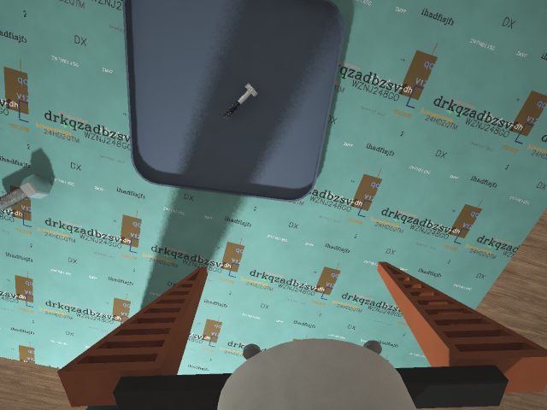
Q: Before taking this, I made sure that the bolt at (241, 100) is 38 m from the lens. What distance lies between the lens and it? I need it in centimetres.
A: About 38 cm, going by the photo. Is 38 m a typo?
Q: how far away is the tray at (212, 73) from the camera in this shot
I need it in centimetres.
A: Depth: 38 cm.
